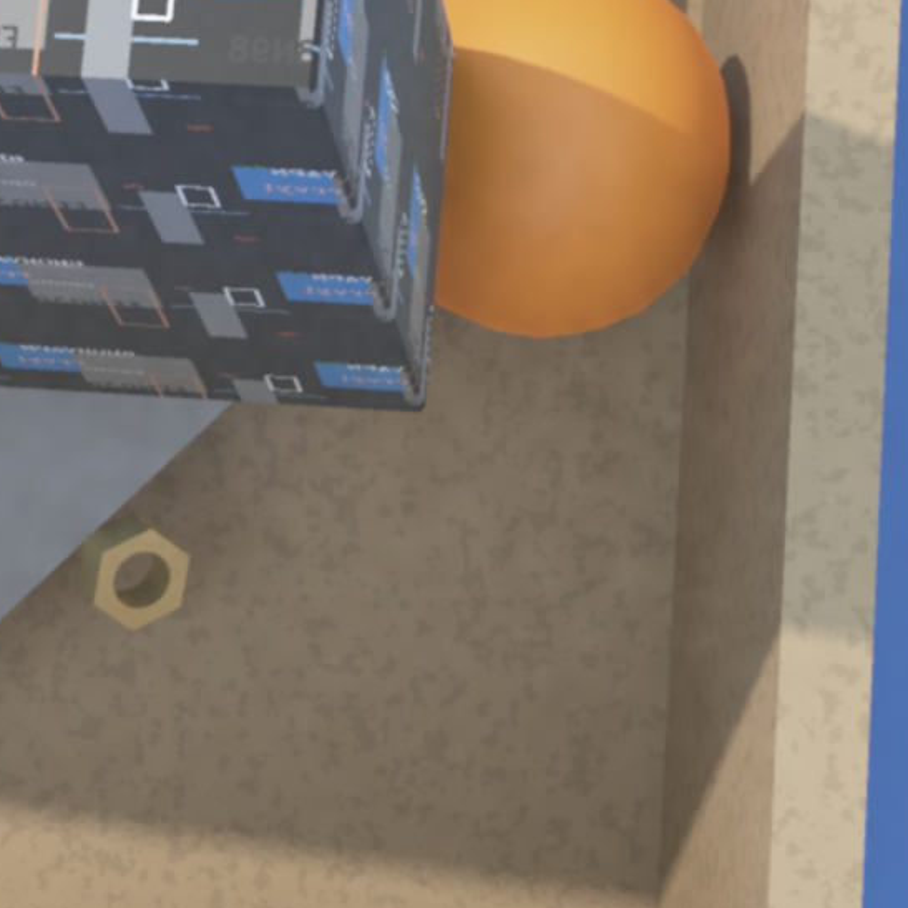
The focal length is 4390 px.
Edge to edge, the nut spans 2 cm.
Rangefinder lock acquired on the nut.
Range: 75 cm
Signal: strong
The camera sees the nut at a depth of 75 cm.
